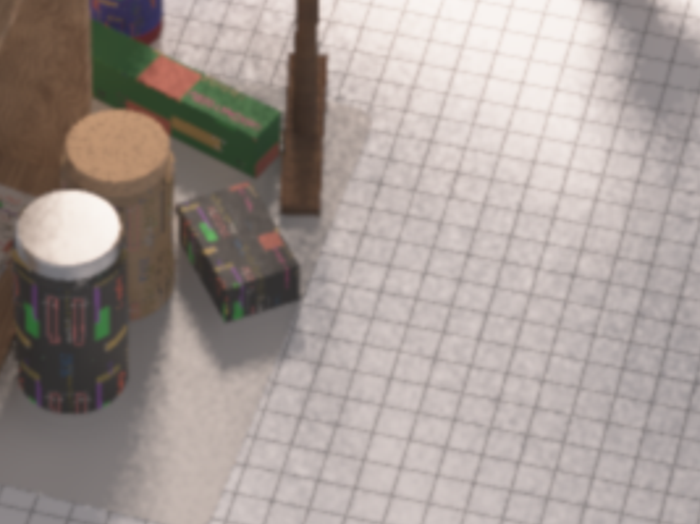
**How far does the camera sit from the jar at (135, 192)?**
roughly 3.04 meters

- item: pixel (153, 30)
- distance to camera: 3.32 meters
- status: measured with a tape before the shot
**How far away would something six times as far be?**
19.92 meters

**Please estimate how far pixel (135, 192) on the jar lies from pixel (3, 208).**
roughly 0.17 meters

